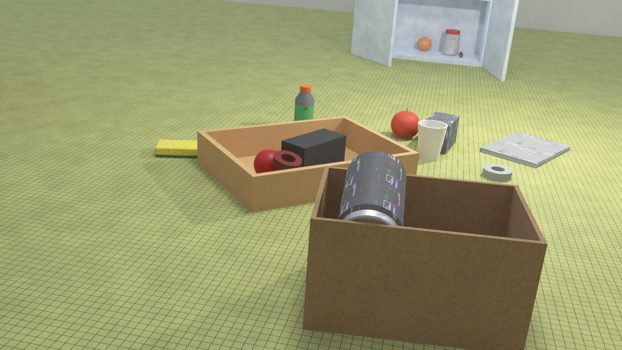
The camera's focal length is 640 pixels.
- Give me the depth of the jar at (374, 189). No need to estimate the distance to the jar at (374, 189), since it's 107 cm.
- 107 cm
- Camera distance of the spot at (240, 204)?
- 158 cm
